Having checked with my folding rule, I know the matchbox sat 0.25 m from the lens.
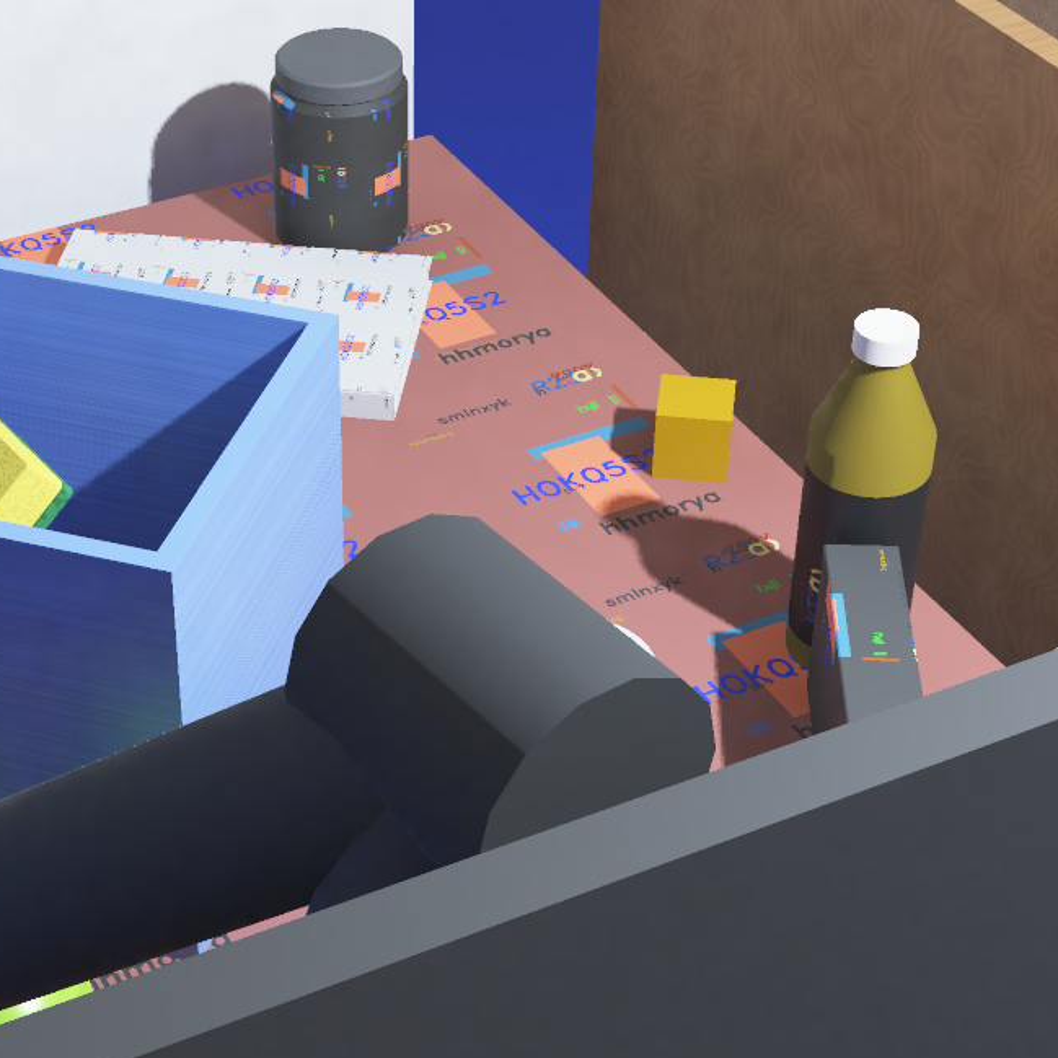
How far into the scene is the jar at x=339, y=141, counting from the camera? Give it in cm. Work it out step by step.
Actual span ≈ 13.3 cm
Endpoints: (338, 28), (338, 248)
Apparent span = 248 − 28 = 220 px
Focal length ≈ 2650 px
Distance from the camera = focal length × actual span ÷ apparent span = 2650 × 13.3 ÷ 220 = 160.2 cm
